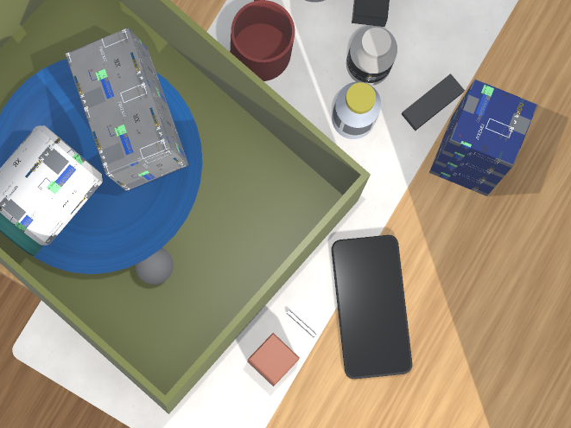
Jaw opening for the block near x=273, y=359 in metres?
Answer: About 0.04 meters across.
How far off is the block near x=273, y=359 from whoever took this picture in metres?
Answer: Close to 2.12 meters.
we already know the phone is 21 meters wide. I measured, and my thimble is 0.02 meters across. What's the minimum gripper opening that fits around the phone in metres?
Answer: It looks closer to 0.07 meters, so I'd double-check that 21 meters.
